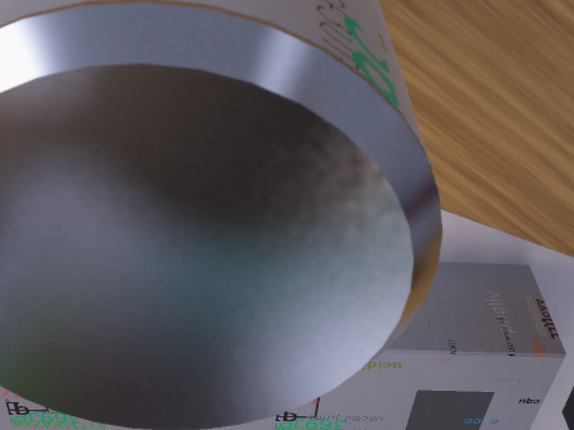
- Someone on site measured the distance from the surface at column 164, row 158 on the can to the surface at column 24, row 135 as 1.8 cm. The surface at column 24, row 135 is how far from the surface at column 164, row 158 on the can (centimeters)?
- 1.8 cm
